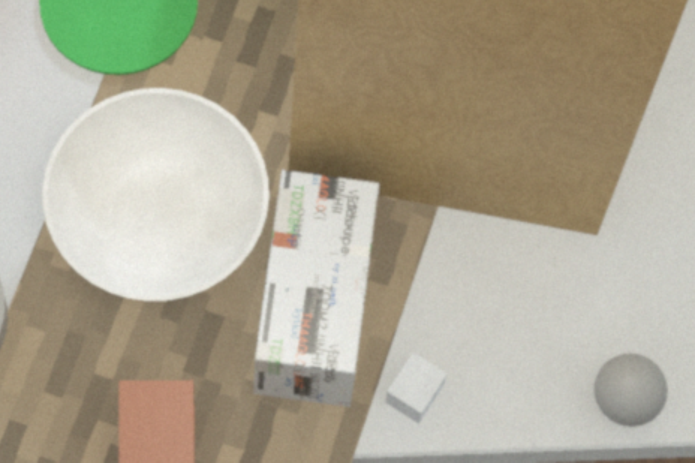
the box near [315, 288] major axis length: 0.4ft
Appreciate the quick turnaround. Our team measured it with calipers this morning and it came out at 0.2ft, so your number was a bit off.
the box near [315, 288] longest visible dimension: 0.2ft
